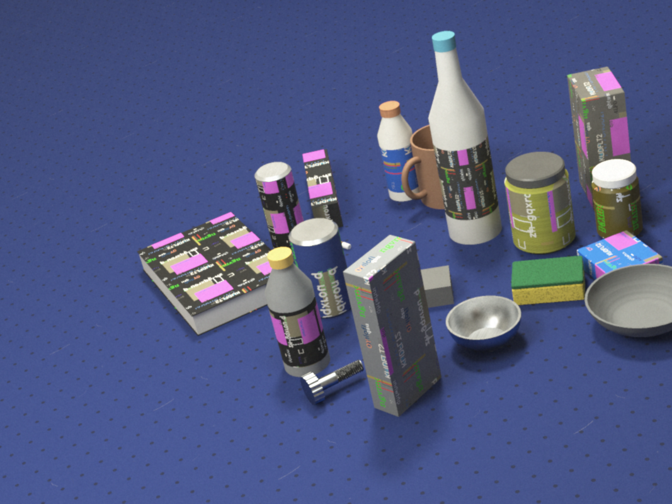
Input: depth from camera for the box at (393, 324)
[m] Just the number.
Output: 1.5
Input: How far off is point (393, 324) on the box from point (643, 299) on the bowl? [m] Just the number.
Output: 0.35
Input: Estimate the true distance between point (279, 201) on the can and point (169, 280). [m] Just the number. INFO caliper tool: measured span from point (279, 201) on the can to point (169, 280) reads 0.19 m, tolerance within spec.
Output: 0.19
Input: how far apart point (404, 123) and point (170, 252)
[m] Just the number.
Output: 0.39
